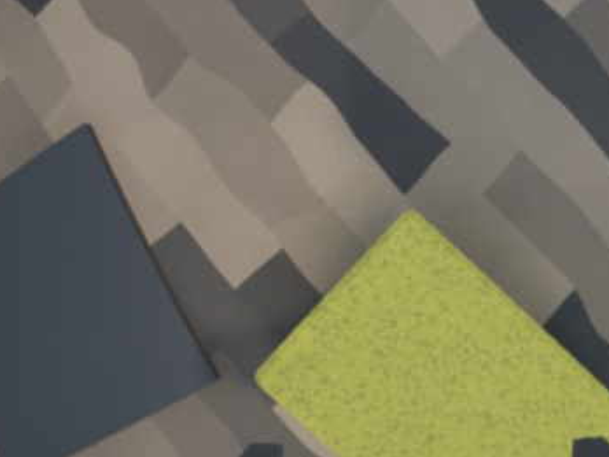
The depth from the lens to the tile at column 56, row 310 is 23.2 centimetres.
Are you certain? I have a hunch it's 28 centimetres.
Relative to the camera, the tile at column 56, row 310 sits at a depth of 23.2 centimetres.
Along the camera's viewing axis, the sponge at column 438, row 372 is 18.3 centimetres out.
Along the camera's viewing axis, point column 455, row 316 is 18.2 centimetres out.
